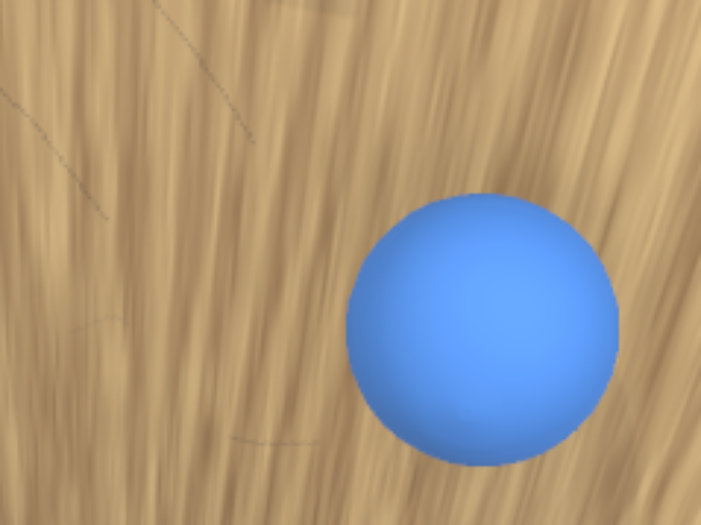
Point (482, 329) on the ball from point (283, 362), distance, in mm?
68
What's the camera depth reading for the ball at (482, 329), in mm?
161
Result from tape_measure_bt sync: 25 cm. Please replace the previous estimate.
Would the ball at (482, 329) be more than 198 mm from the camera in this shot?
Yes
